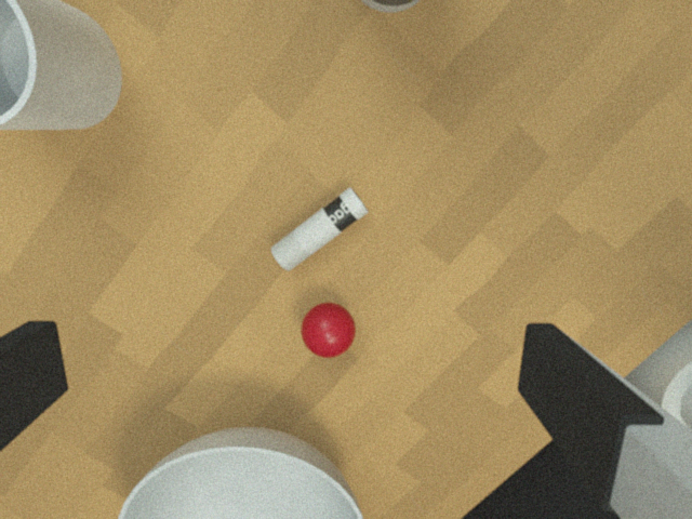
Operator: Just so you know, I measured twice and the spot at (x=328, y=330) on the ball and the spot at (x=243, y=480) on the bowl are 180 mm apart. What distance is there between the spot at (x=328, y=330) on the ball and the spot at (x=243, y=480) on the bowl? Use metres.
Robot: 0.18 m.
